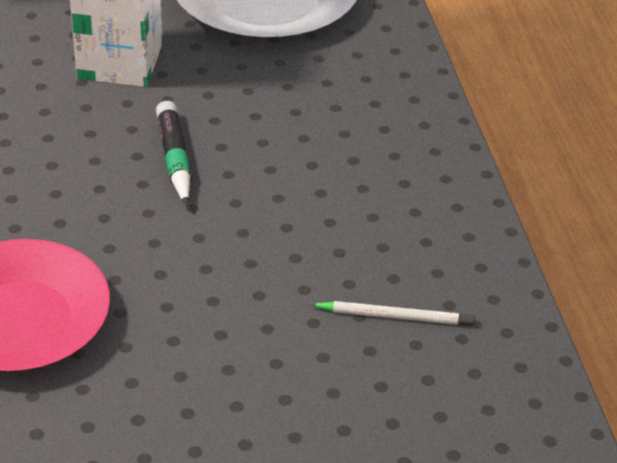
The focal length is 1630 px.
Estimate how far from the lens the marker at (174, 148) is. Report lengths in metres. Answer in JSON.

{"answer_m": 1.41}

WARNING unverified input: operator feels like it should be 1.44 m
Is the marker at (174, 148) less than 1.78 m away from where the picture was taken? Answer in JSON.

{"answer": true}

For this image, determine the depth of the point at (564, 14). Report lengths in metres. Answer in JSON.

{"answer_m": 2.72}

